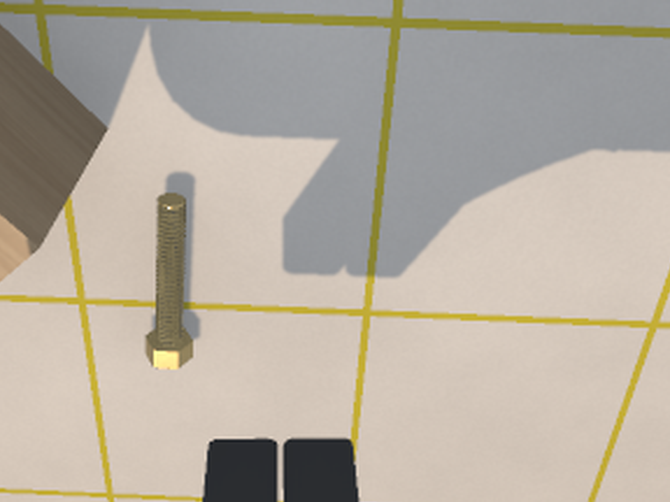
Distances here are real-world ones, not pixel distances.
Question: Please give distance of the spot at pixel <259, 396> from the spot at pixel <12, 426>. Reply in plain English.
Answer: Roughly 5.3 centimeters in a straight line.

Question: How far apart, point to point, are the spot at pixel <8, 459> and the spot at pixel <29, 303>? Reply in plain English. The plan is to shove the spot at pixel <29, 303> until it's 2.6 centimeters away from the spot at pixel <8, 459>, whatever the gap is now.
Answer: Just about 4.3 centimeters.

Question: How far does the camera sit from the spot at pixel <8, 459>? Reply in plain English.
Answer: The camera is 16.6 centimeters from the spot at pixel <8, 459>.

